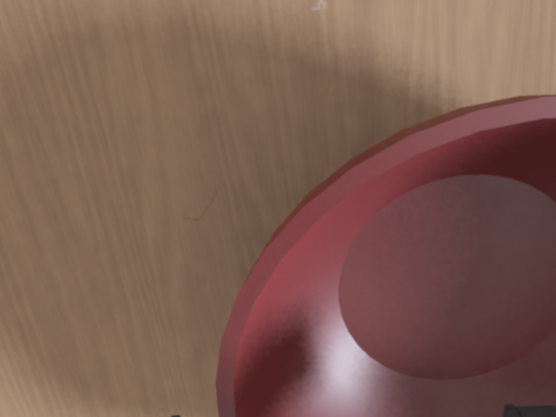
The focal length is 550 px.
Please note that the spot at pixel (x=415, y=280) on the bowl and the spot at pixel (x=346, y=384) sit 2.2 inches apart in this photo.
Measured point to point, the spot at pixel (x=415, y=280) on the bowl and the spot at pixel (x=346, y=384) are 2.2 inches apart.
